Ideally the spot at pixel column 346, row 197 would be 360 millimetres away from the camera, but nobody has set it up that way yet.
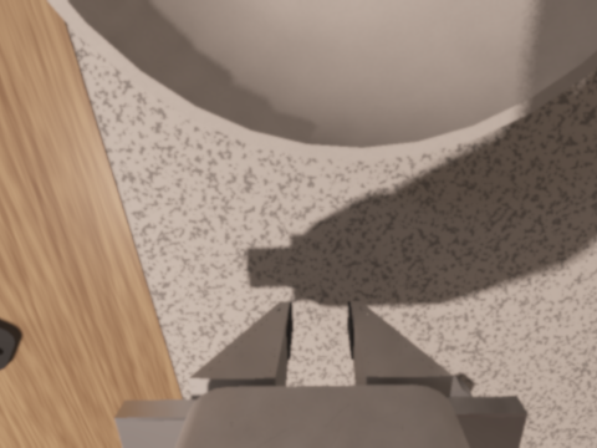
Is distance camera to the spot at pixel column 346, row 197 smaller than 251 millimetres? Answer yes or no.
Yes

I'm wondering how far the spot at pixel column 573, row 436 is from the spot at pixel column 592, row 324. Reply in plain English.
I'd say 68 millimetres.

